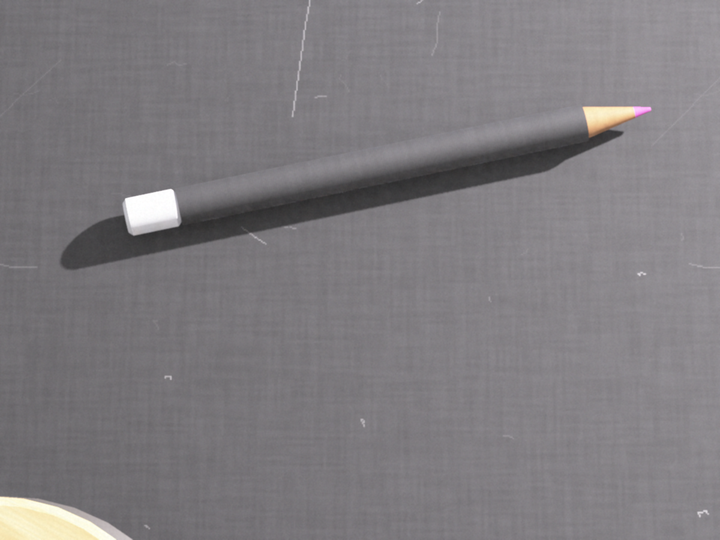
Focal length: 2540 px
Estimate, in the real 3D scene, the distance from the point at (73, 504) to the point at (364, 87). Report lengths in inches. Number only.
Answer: 5.2
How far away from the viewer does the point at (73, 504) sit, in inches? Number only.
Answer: 24.7
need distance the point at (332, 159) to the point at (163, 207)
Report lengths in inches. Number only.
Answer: 1.7
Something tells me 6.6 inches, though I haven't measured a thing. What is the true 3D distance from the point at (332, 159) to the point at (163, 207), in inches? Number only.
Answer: 1.7
